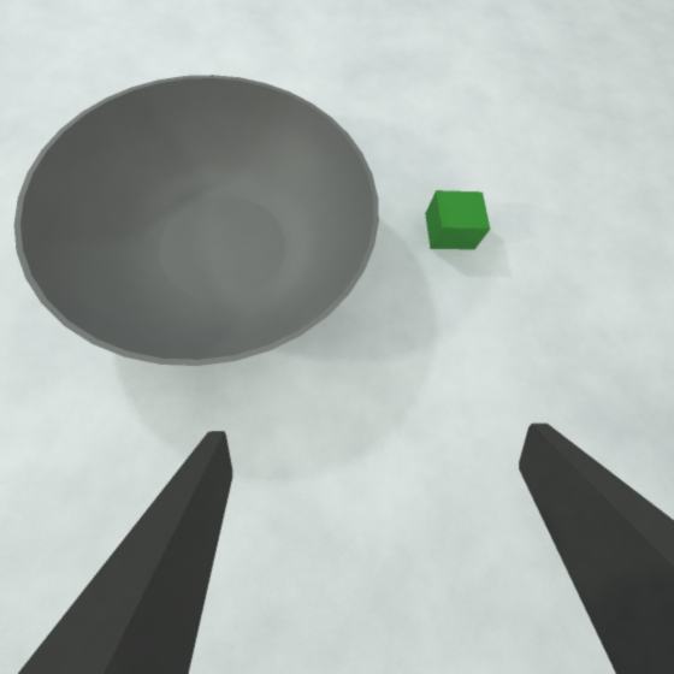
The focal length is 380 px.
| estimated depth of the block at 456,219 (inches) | 10 |
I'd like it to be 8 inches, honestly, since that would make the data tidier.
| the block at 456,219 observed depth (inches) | 10 |
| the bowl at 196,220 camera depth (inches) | 10 |
